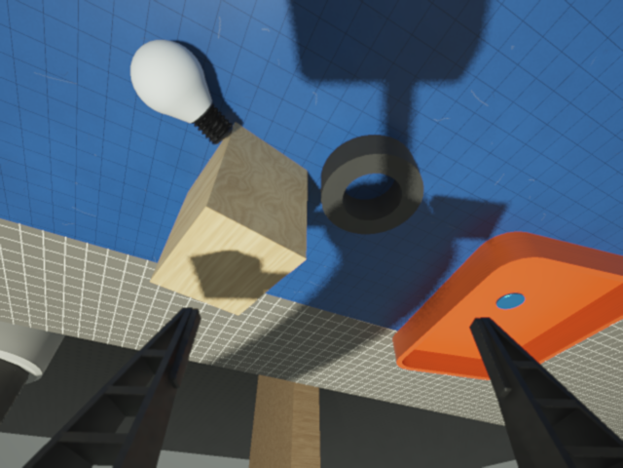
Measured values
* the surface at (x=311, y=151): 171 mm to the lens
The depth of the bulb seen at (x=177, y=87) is 123 mm.
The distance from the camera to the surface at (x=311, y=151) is 171 mm.
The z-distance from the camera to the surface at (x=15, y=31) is 132 mm.
